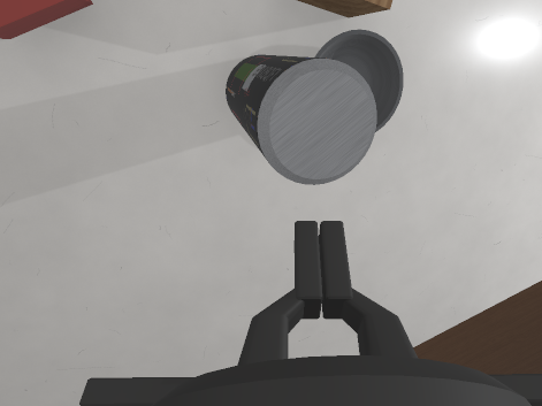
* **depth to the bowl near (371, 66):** 26 cm.
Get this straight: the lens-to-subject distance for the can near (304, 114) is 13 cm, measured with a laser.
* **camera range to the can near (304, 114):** 13 cm.
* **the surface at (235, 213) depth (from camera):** 28 cm.
